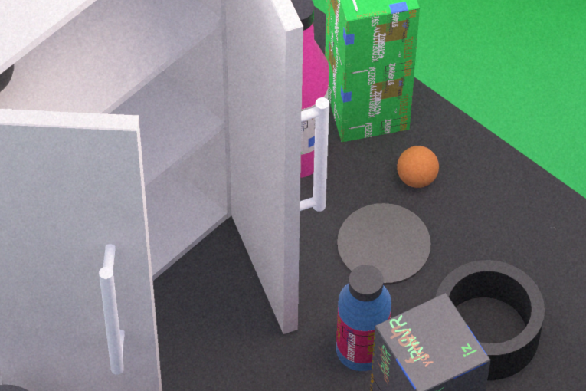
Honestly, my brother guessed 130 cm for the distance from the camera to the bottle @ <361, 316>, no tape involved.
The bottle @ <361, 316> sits 204 cm from the camera.
